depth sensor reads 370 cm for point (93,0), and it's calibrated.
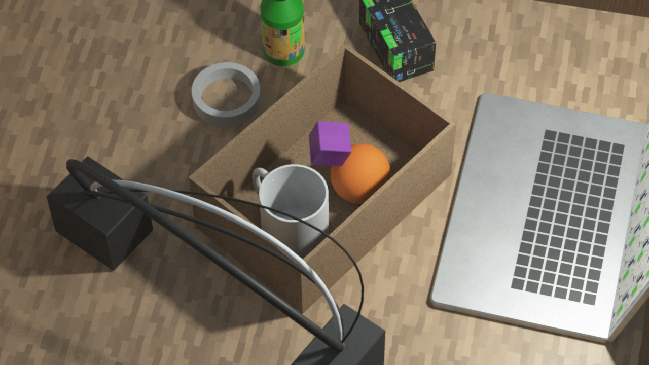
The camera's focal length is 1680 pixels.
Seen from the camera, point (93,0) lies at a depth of 370 cm.
